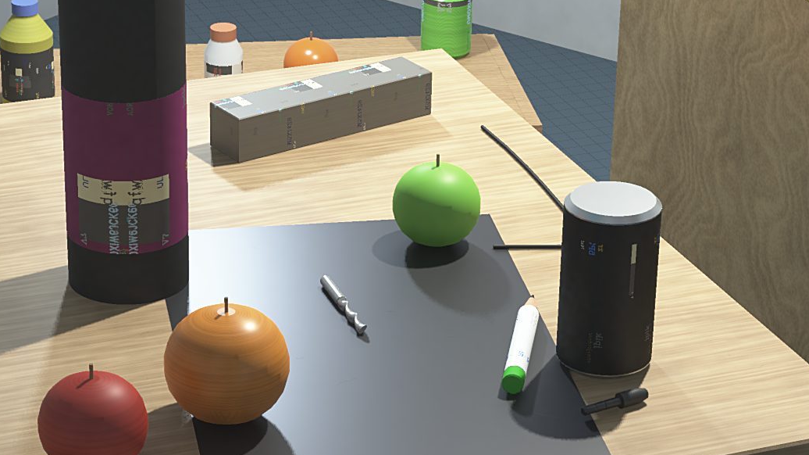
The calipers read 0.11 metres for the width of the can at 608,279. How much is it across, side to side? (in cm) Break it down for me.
Physical size = 11.0 cm (as stated)
No estimate is needed, so the answer is 11.0 cm.
